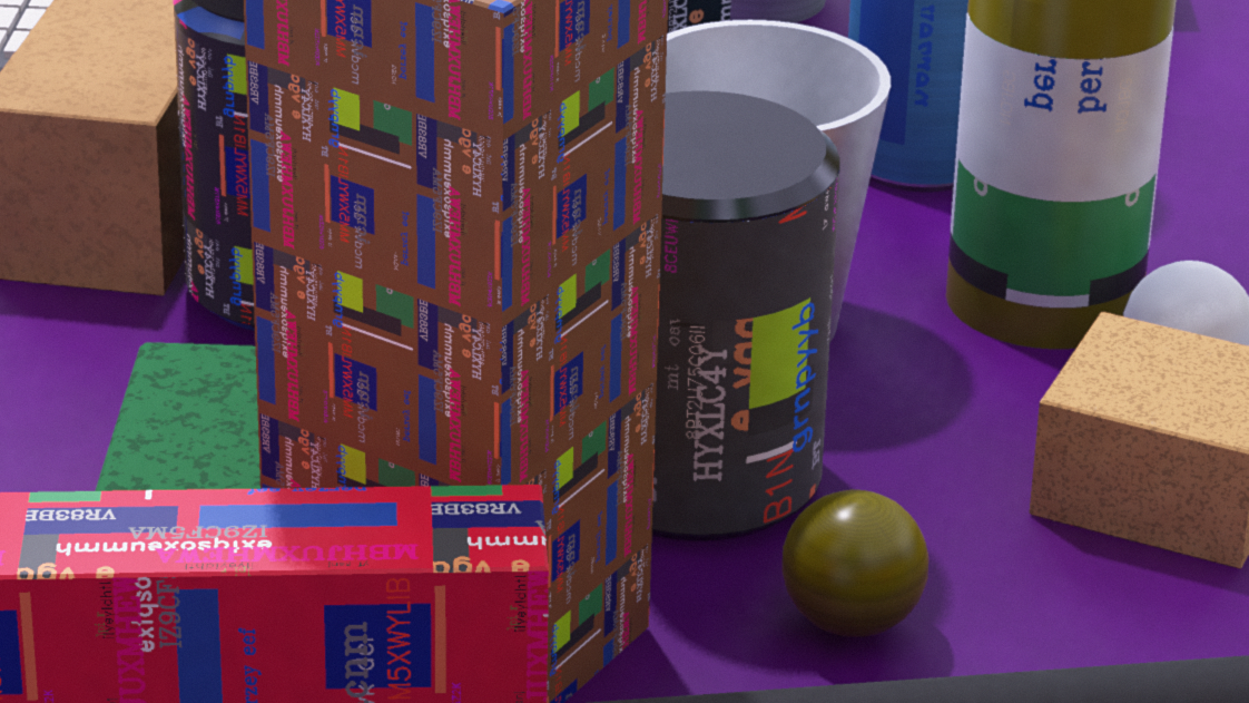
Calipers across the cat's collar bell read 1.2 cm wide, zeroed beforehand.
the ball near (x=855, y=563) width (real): 3.9 cm
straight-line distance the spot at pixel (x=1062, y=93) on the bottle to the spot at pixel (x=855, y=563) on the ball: 19 cm
